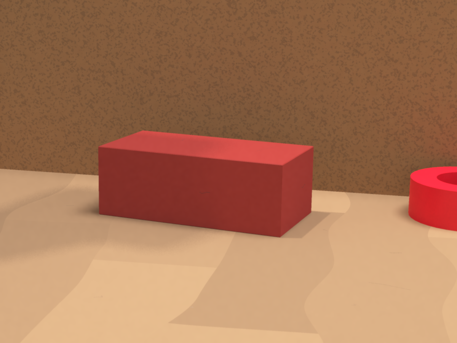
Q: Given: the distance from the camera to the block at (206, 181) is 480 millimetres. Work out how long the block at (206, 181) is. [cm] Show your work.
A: Depth ≈ 48.0 cm (as stated)
Opposite edges: (98, 173), (311, 193)
Span in the image = √((311 − 98)² + (193 − 173)²) = 214 px
Focal length ≈ 990 px
True span = depth × span in the image ÷ focal length = 48.0 × 214 ÷ 990 = 10.4 cm
